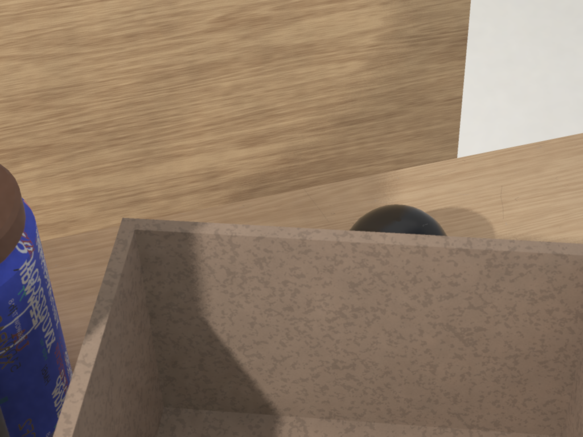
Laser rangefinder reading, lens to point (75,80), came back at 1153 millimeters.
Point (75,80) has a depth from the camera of 1153 millimeters.
